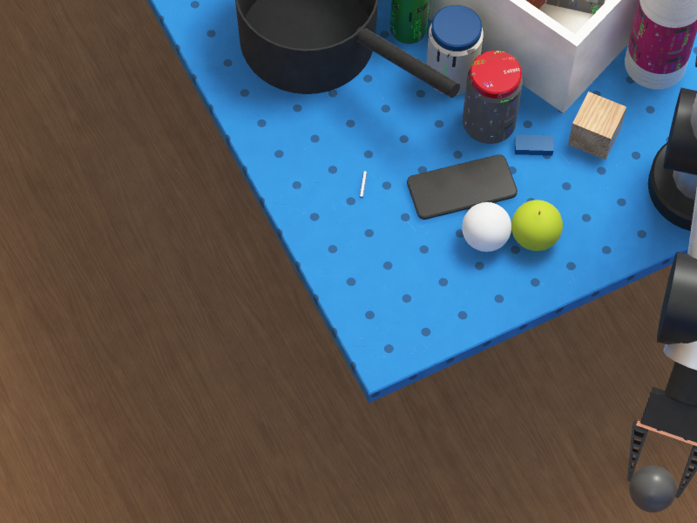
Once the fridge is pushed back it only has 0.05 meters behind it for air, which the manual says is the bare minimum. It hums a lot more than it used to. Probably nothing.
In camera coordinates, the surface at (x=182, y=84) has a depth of 3.69 meters.
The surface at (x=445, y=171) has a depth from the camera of 2.87 meters.
